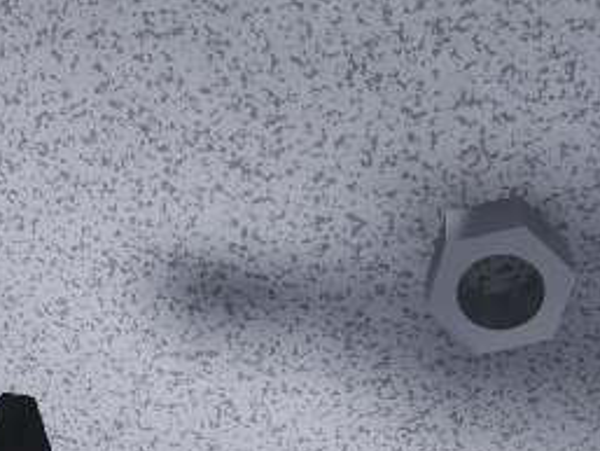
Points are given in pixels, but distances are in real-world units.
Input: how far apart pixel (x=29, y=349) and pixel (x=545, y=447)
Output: About 12 centimetres.
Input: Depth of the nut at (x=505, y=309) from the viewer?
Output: About 17 centimetres.
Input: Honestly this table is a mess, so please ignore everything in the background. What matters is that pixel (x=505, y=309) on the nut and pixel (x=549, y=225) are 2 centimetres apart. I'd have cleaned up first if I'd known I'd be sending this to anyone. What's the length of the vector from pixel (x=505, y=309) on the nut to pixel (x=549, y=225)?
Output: 2 centimetres.
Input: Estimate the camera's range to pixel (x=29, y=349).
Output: About 21 centimetres.
